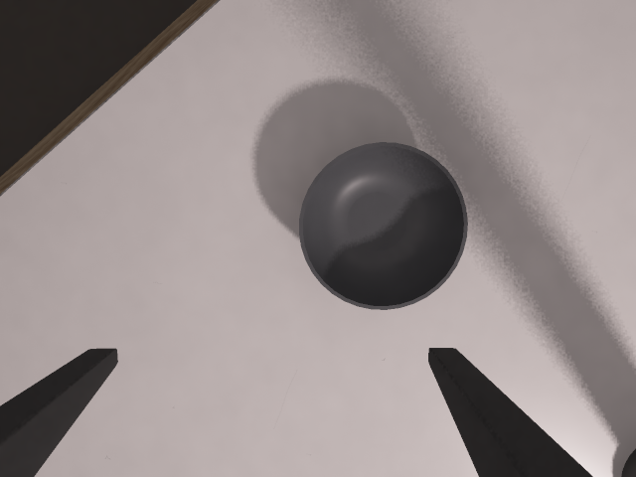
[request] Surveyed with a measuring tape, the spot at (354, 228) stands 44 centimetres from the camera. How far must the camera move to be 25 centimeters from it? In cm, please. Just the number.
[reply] 19
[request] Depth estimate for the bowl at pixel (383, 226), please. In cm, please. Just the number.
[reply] 44
